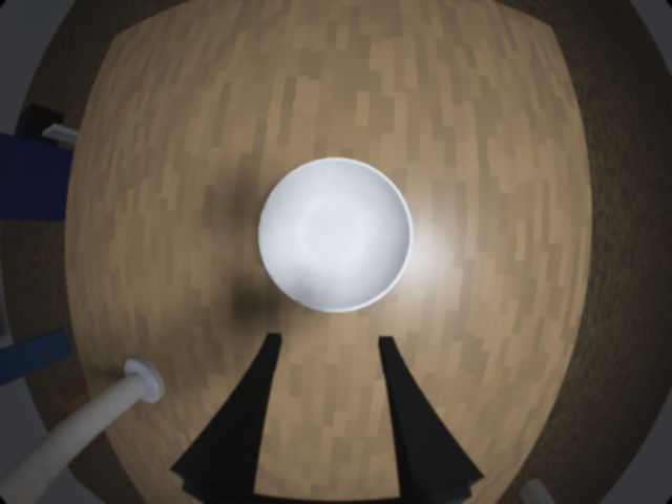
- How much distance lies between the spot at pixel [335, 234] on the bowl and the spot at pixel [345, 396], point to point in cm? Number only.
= 22.1
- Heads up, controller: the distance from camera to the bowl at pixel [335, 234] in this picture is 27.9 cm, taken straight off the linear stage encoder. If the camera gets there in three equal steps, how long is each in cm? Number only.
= 9.3
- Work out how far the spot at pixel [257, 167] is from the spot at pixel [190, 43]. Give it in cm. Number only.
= 28.6
